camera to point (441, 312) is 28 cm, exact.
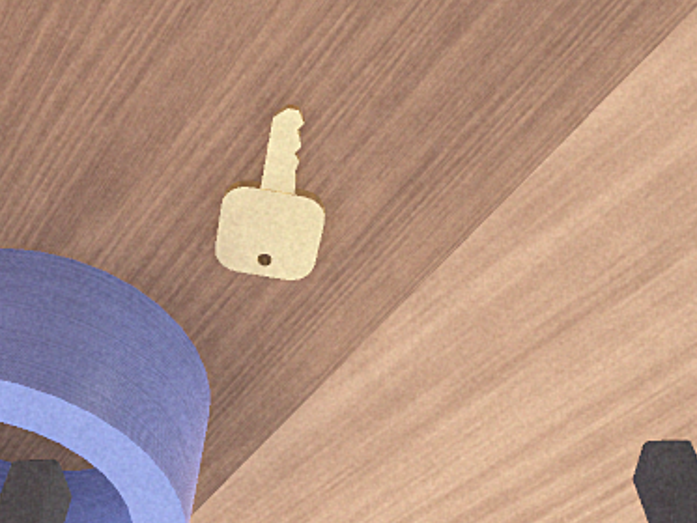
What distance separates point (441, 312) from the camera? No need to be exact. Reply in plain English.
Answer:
Using the given value, 28 cm.
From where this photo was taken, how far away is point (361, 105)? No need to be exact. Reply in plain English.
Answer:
24 cm.
